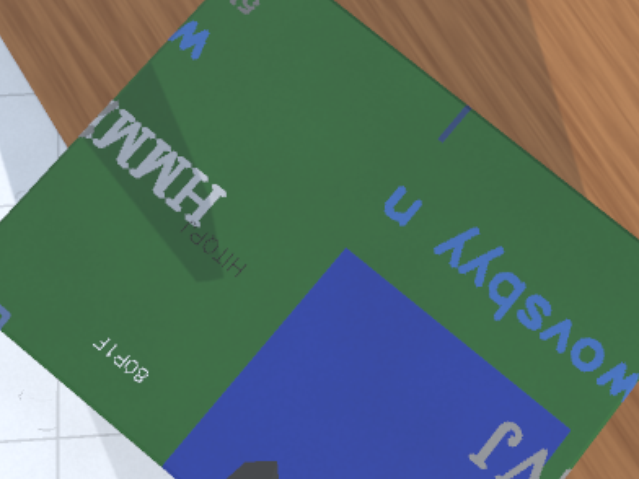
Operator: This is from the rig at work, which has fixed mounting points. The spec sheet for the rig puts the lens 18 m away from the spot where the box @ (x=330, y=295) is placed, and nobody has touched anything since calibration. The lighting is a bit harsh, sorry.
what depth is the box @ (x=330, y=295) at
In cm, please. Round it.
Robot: Roughly 18 centimeters. The 18 m figure must have the wrong number or unit.
